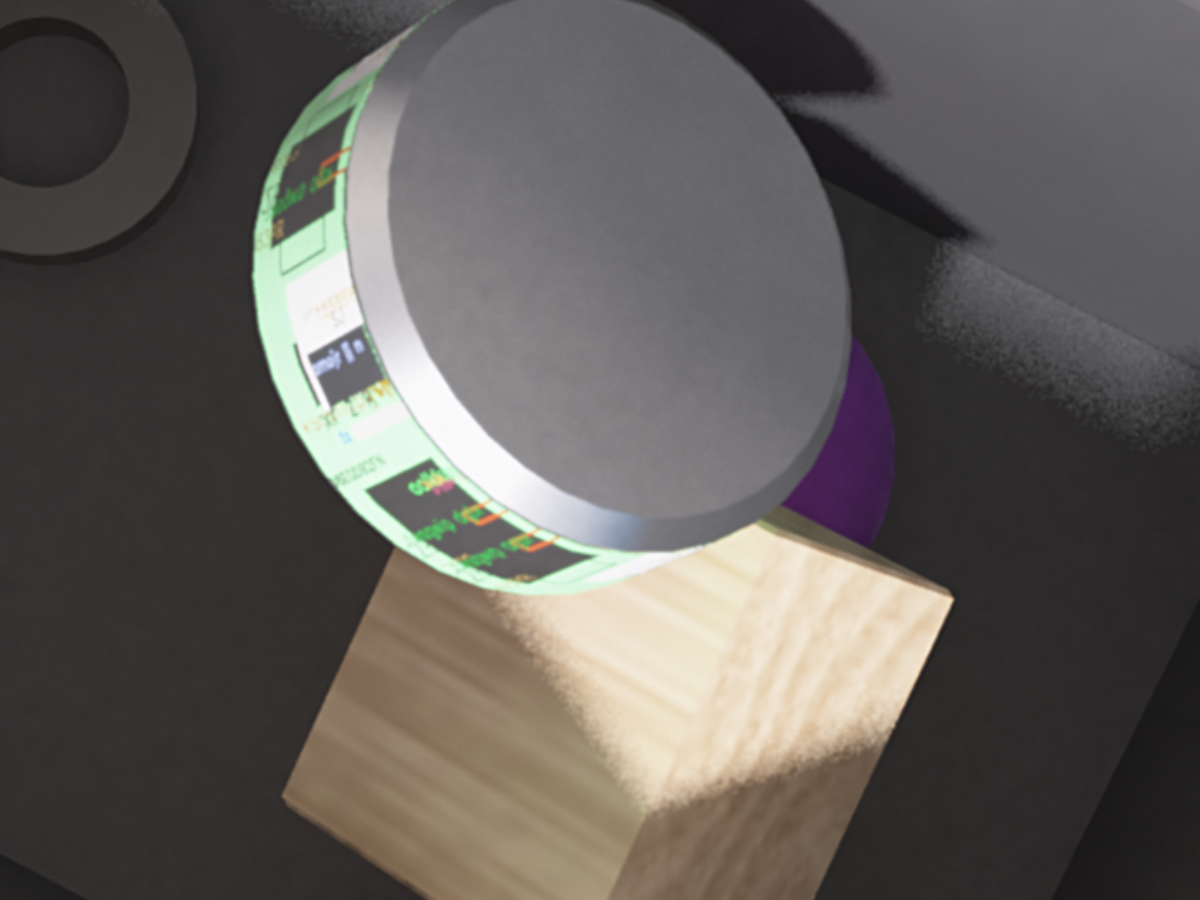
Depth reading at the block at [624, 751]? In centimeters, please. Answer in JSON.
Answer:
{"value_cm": 51.9}
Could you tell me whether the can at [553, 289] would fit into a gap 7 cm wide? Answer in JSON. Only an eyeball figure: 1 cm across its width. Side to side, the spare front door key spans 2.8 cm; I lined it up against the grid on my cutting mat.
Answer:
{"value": false}
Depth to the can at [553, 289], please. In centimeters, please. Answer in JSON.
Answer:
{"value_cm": 47.9}
